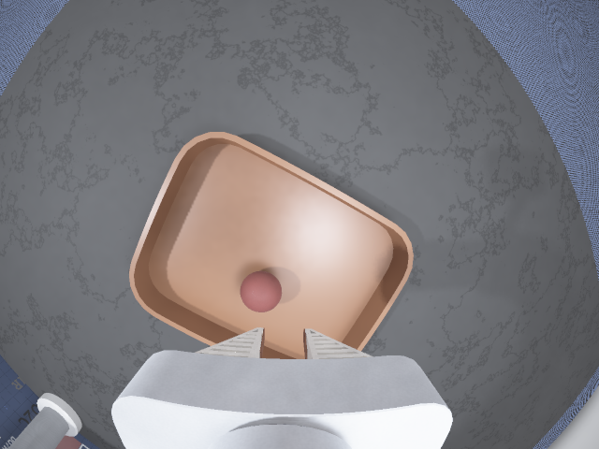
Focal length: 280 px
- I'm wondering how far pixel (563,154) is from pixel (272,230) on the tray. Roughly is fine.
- 1.92 metres.
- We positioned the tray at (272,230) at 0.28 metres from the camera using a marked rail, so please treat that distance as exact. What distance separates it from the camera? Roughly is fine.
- 0.28 metres.
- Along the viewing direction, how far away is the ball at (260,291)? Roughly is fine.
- 0.25 metres.
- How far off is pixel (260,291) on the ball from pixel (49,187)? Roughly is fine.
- 0.29 metres.
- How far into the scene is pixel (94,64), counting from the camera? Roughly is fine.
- 0.23 metres.
